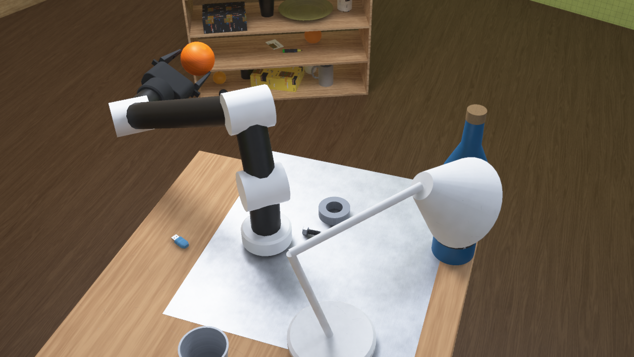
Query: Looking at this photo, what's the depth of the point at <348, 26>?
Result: 2.847 meters
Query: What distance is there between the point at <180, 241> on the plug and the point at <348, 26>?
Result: 1.872 meters
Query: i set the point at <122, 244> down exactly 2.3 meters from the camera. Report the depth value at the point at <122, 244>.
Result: 2.3 meters
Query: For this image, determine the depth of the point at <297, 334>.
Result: 1.002 meters
